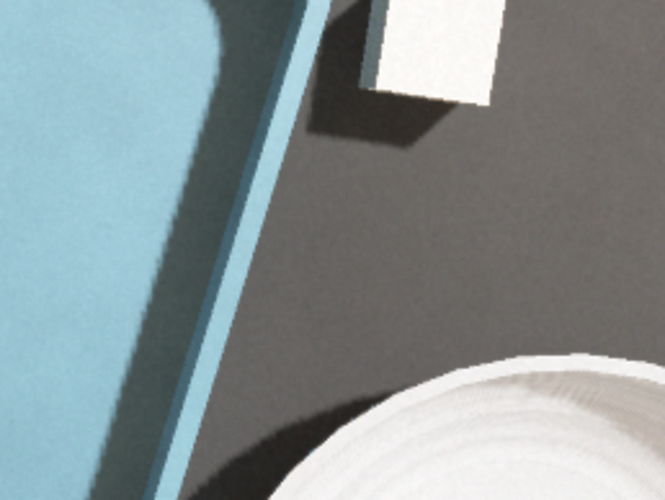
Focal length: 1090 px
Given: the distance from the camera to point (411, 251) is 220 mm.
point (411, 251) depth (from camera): 220 mm
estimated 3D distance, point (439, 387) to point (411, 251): 37 mm
